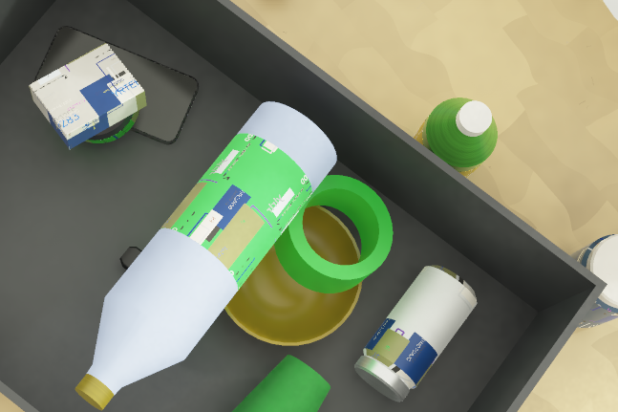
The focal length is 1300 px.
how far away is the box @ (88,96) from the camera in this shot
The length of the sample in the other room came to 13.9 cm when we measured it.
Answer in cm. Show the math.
Real size: about 9.0 cm
Edge pixels: (46, 118), (129, 71)
Size in pixels = sqrt((129 - 46)^2 + (118 - 71)^2) = 95 px
Depth = focal length * real size / size in pixels = 1300 * 9.0 / 95 = 123.2 cm
